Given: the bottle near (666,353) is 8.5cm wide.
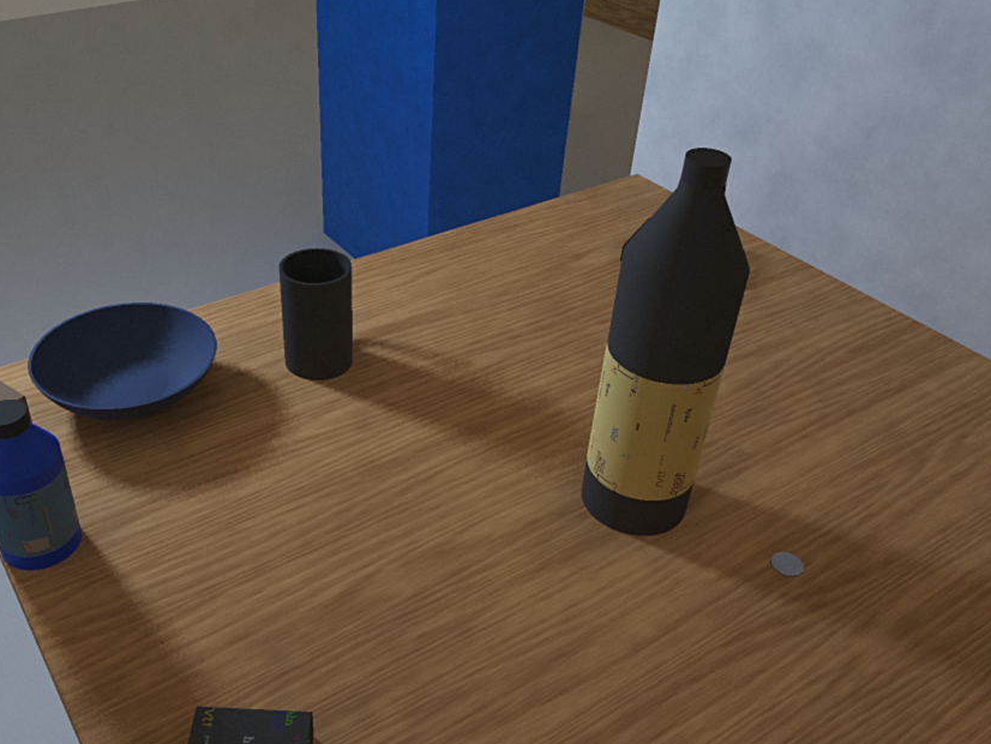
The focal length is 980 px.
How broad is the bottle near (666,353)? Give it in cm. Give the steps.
Real size = 8.5 cm (your figure)
So the width is 8.5 cm.
